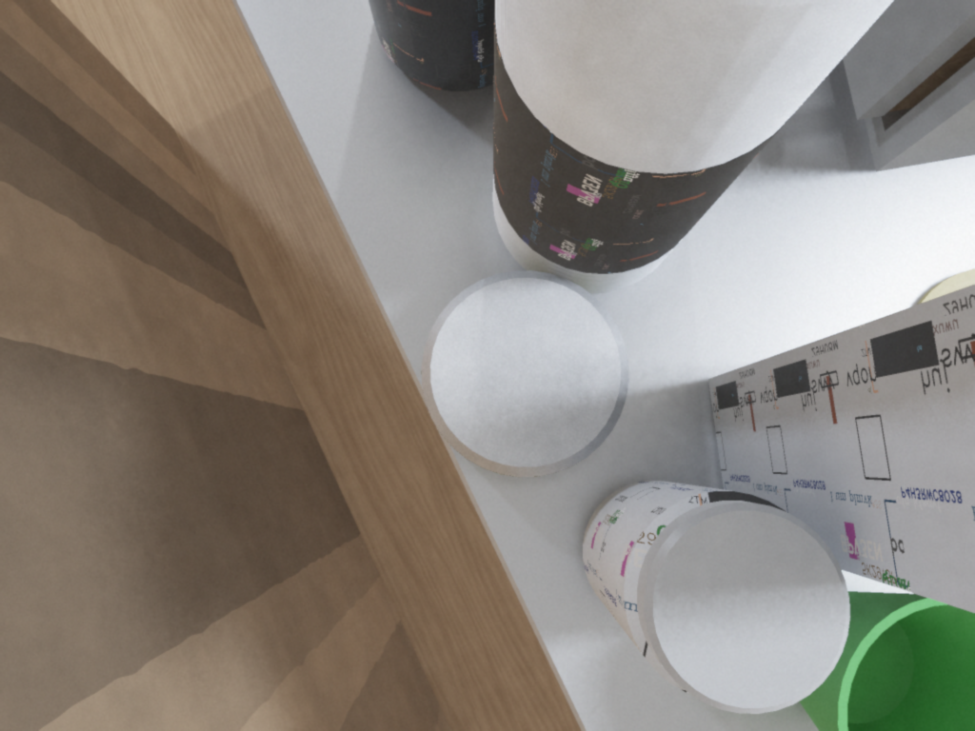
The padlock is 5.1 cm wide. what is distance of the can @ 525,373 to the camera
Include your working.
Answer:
Real size ≈ 8.4 cm
Edge pixels: (422, 373), (628, 373)
Size in the image = 628 - 422 = 206 px
Focal length ≈ 800 px
Distance = focal length × real size / size in the image = 800 × 8.4 / 206 = 32.6 cm
